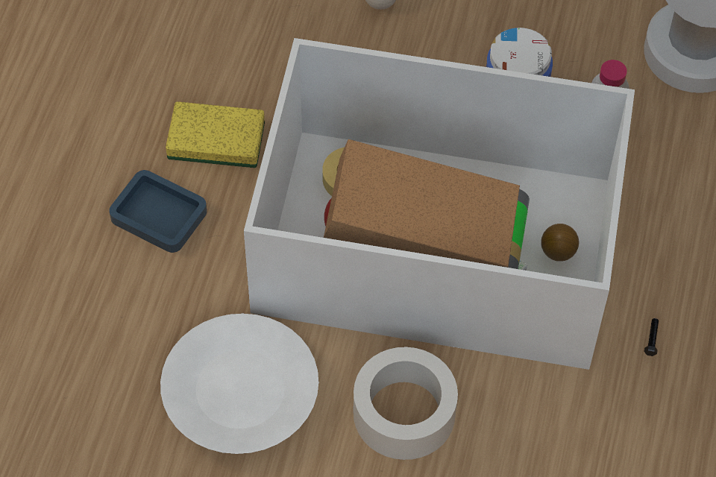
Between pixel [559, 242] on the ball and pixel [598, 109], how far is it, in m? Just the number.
0.15
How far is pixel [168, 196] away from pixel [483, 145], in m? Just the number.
0.37
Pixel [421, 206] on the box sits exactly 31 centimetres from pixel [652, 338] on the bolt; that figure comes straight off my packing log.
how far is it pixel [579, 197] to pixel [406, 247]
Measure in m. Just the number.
0.29
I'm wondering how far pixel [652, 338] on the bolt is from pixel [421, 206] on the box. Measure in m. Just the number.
0.31
